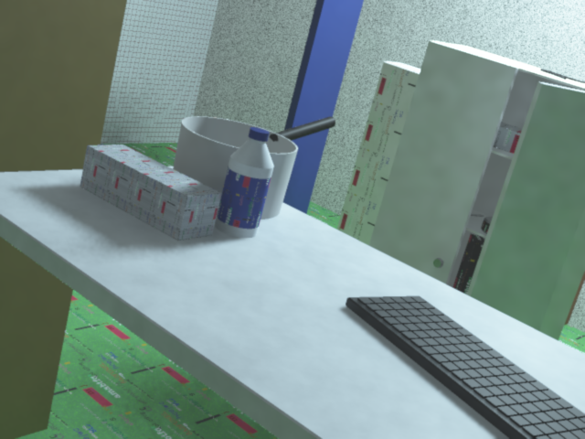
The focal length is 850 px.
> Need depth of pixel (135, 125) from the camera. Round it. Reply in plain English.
Roughly 188 inches.
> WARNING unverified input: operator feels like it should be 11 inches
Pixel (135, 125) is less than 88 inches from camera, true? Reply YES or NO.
NO
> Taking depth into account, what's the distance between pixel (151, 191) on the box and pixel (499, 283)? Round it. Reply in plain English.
About 42 inches.
